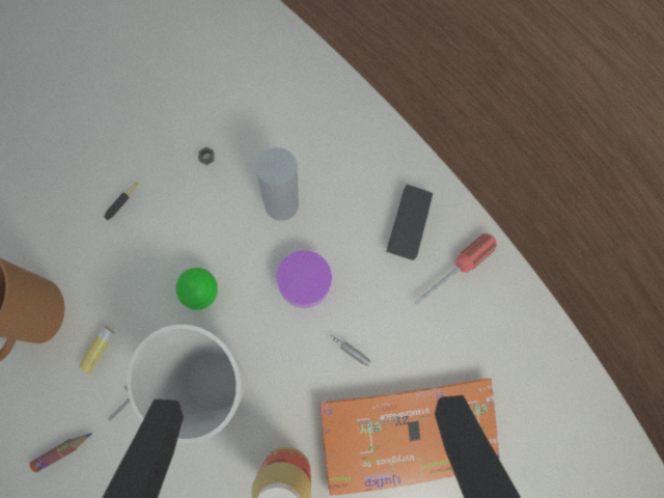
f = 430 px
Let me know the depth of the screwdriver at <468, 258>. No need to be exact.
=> It's 41 centimeters away.
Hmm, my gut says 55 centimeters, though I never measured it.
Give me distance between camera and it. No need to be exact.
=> That's 41 centimeters.
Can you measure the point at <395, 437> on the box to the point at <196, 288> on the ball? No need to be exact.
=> About 22 centimeters, straight-line.
